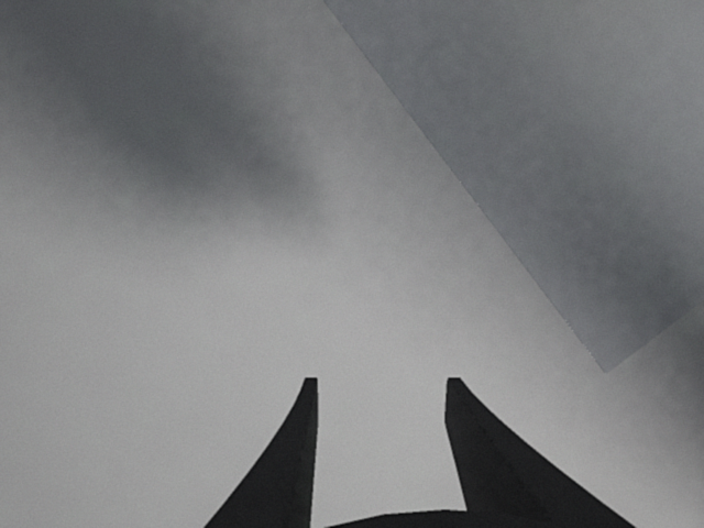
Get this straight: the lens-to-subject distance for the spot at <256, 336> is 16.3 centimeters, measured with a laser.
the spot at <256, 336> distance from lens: 16.3 centimeters.
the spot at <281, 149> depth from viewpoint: 16.2 centimeters.
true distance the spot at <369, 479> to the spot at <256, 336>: 6.2 centimeters.
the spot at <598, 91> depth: 16.2 centimeters.
